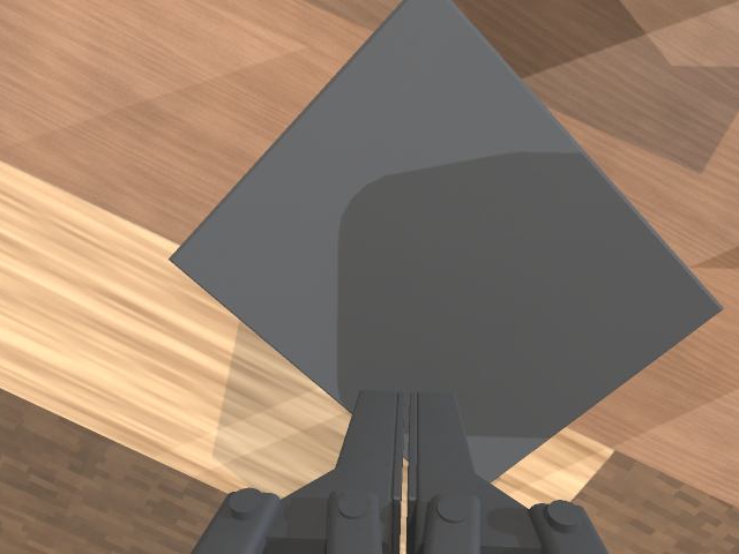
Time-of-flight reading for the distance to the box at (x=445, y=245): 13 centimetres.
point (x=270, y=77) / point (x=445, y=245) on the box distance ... 12.2 centimetres.
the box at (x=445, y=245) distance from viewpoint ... 13 centimetres.
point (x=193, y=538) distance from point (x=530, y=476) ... 114.3 centimetres.
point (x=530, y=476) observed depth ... 27.4 centimetres.
